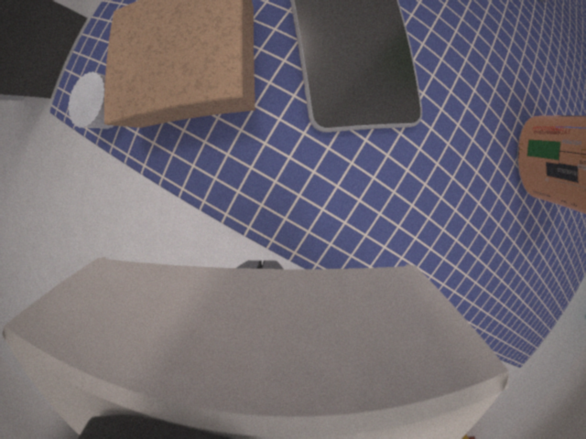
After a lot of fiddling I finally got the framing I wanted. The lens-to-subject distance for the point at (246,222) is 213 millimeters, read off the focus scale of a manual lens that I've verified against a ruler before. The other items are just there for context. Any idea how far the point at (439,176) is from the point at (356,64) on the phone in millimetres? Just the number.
124
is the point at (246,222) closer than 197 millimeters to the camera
nope
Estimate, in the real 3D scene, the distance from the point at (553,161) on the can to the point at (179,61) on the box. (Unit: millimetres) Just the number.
324
